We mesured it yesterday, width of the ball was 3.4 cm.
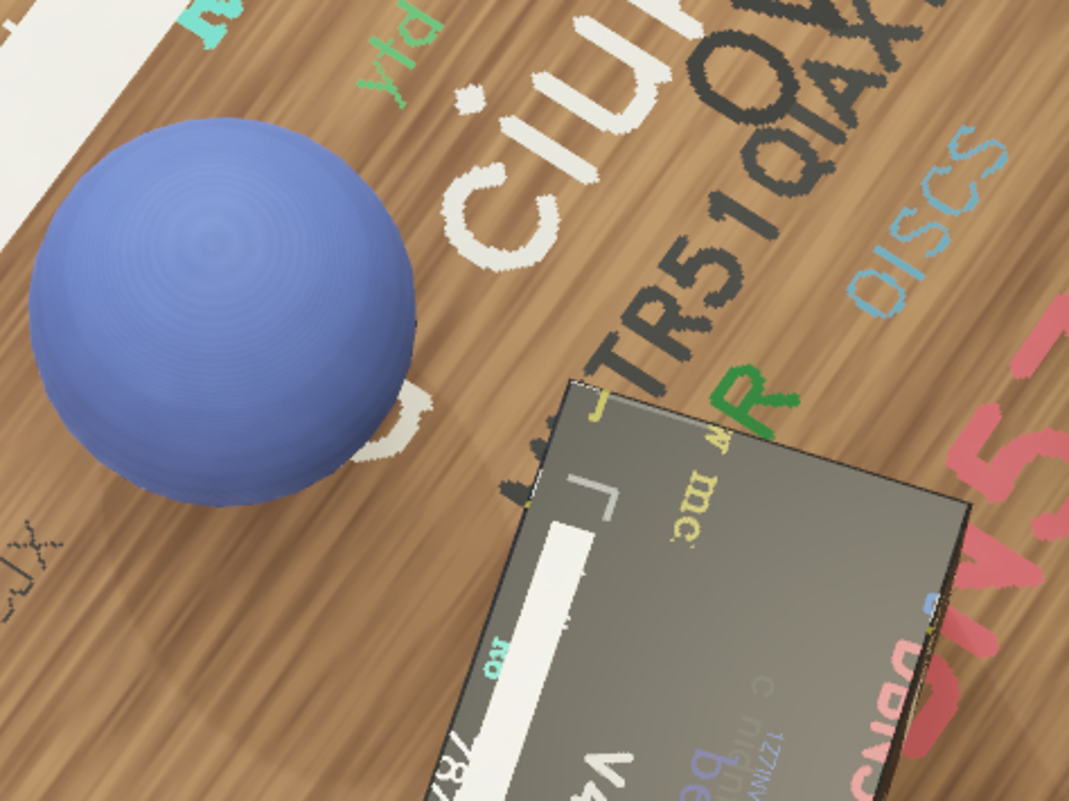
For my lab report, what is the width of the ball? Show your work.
True size = 3.4 cm (your figure)
No estimate is needed, so the answer is 3.4 cm.
